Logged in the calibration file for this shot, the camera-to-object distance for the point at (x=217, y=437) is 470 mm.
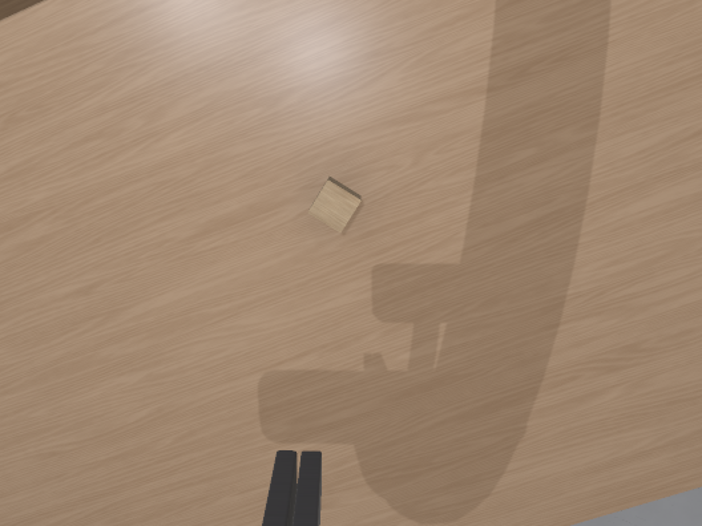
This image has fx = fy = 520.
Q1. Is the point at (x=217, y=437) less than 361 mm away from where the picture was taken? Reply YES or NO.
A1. NO

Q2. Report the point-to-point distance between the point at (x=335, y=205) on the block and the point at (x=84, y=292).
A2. Approximately 229 mm

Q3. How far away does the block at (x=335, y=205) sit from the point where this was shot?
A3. Approximately 388 mm

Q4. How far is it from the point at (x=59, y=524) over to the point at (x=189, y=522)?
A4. Approximately 124 mm

